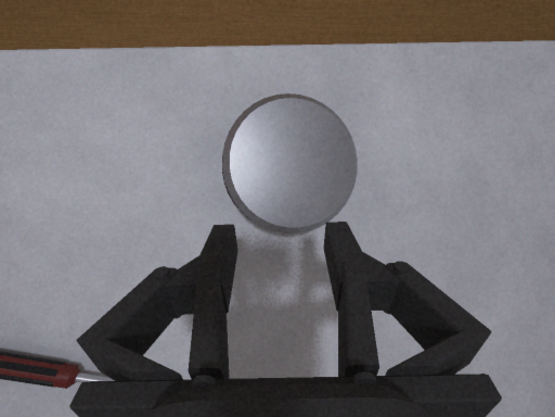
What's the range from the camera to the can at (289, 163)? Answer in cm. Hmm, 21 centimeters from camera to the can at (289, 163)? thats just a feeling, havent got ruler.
16.9 centimeters.

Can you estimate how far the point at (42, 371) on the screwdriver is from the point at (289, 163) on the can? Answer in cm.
19 centimeters.

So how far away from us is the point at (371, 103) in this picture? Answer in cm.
21.5 centimeters.

